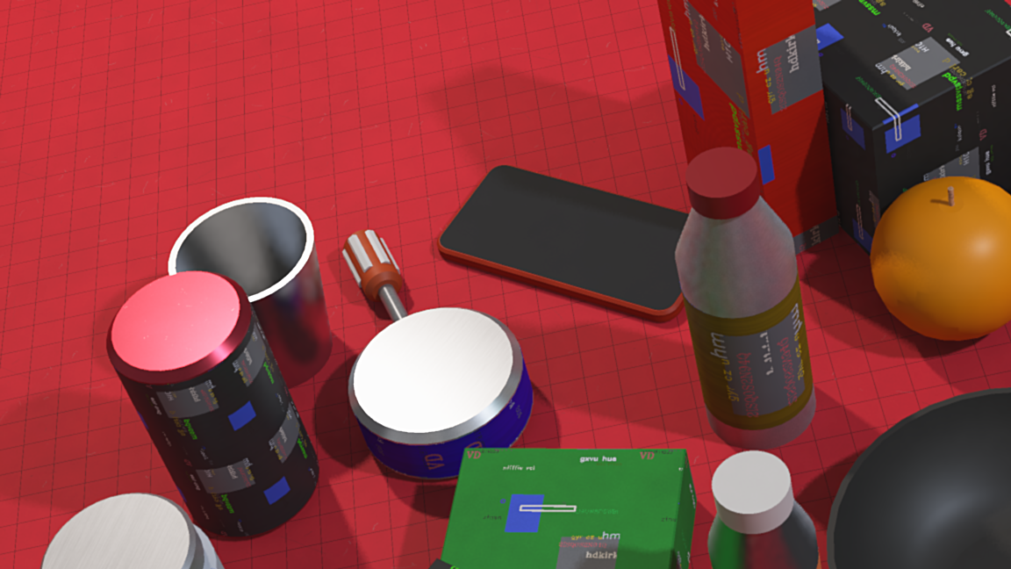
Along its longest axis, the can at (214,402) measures 0.132 meters.
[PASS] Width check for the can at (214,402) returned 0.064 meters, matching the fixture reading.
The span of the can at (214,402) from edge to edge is 0.064 meters.
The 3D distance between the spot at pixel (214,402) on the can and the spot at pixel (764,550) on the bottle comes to 0.258 meters.
